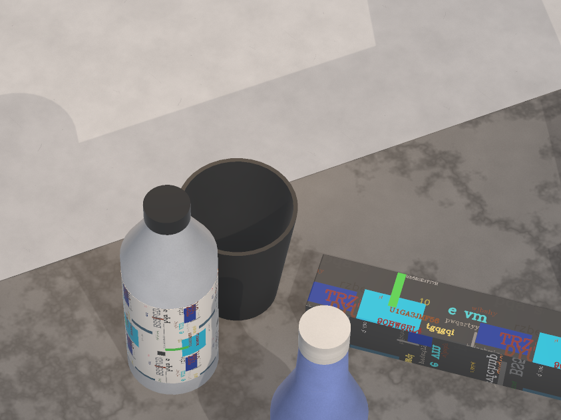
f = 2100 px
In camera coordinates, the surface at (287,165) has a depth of 2.3 meters.
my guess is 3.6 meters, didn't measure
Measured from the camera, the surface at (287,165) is 2.3 meters away.
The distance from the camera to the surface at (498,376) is 1.4 meters.
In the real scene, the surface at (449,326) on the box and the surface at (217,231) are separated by 0.2 meters, point to point.
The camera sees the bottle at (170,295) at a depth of 1.3 meters.
